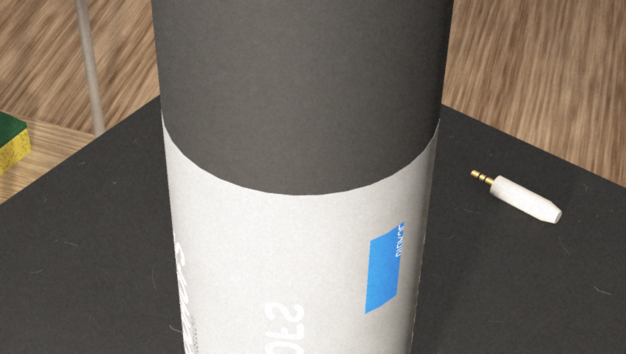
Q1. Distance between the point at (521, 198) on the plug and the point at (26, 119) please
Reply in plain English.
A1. Going straight from the point at (521, 198) on the plug to the point at (26, 119) covers 25.9 inches.

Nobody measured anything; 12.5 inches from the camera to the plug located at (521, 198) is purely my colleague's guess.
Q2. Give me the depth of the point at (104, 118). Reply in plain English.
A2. The z-distance from the camera to the point at (104, 118) is 42.3 inches.

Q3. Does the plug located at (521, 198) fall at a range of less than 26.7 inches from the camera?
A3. yep

